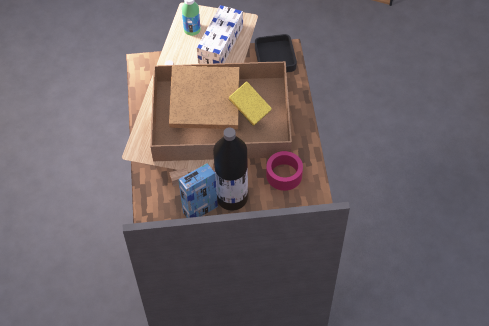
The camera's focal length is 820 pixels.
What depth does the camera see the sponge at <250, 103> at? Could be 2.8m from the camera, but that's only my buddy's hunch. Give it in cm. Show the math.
True size ≈ 10.9 cm
Opposite edges: (237, 89), (262, 117)
Apparent size = √((262 − 237)² + (117 − 89)²) = 38 px
Distance from the camera = focal length × true size ÷ apparent size = 820 × 10.9 ÷ 38 = 235.2 cm
